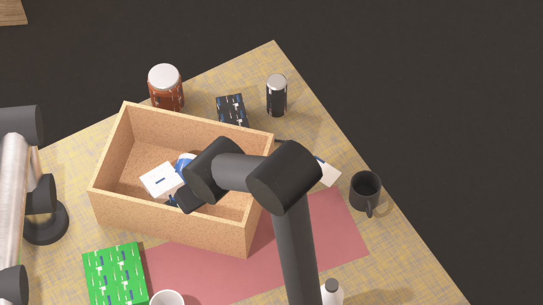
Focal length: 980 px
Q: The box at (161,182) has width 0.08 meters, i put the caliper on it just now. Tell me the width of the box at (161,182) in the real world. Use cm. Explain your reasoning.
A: Physical size ≈ 8.0 cm (as stated)
So the width is 8.0 cm.
